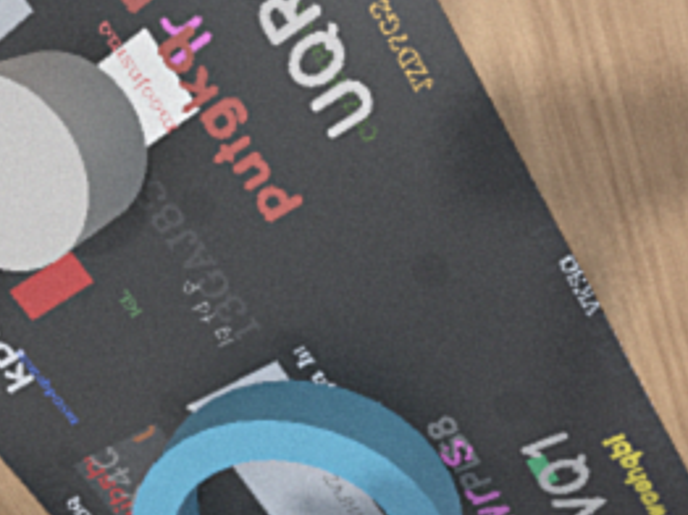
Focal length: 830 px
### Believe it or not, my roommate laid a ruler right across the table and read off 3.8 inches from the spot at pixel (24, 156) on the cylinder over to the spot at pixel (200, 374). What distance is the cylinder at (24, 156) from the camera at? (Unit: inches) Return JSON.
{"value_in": 8.7}

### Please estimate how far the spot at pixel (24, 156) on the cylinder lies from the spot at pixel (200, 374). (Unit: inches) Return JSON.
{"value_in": 3.8}

